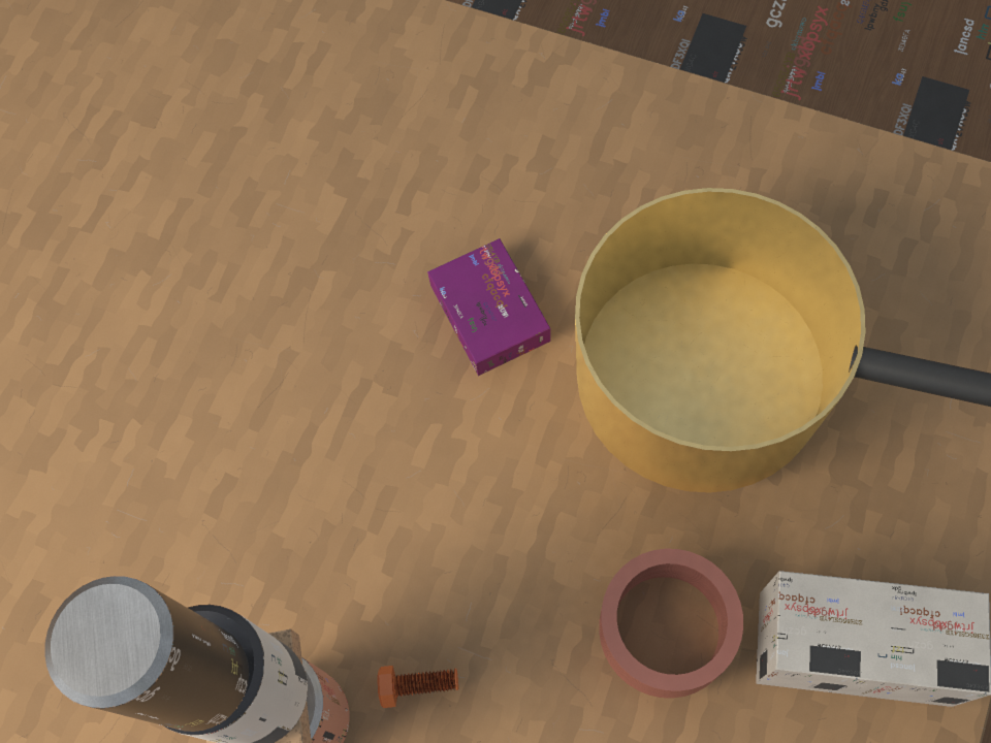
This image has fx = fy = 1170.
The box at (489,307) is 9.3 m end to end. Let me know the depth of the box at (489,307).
around 92 centimetres
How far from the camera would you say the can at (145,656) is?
around 47 centimetres
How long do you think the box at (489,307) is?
Roughly 9.3 centimetres. The 9.3 m figure must have the wrong number or unit.
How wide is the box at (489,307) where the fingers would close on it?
around 6.6 centimetres
